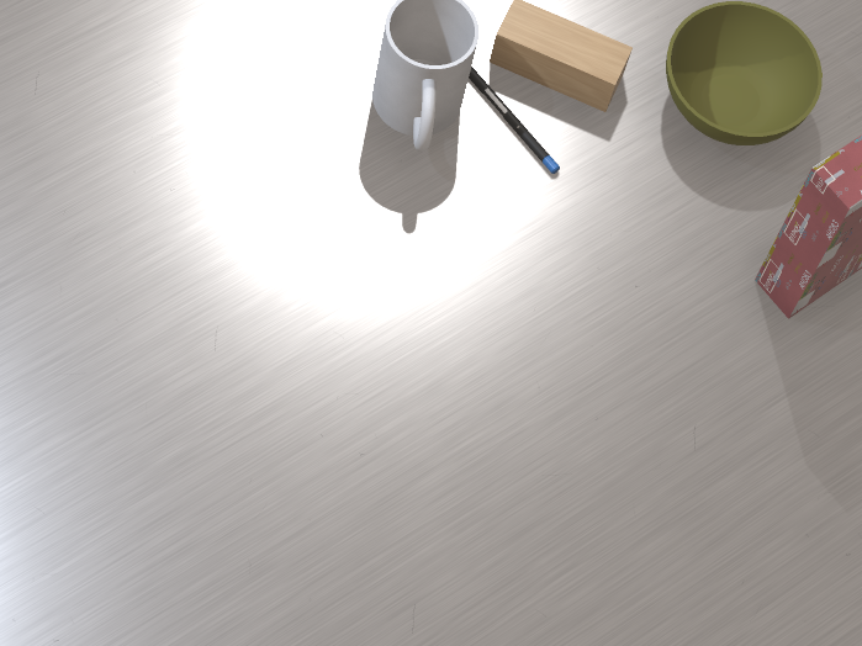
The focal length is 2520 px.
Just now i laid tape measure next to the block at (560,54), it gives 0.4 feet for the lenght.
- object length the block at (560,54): 0.4 feet
